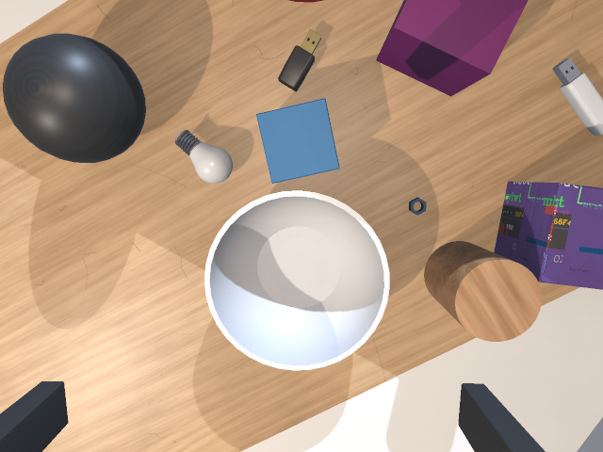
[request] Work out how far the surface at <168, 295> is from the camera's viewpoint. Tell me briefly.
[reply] 25.3 cm.
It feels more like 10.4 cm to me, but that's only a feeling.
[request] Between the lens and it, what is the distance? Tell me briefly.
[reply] Roughly 25.3 cm.
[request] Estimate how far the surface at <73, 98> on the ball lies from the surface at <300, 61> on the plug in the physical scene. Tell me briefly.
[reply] It's about 12.1 cm.
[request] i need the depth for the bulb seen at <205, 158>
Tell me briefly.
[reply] Somewhere near 21.8 cm.
